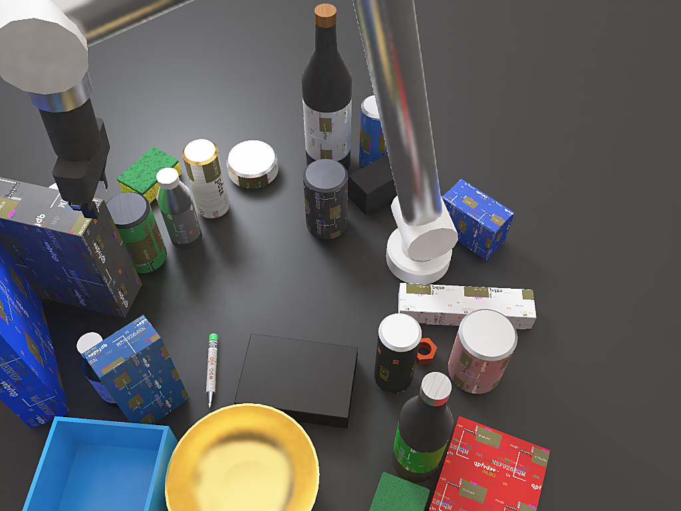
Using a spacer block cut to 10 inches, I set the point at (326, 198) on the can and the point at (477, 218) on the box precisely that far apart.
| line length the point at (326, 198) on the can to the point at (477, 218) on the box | 10 inches |
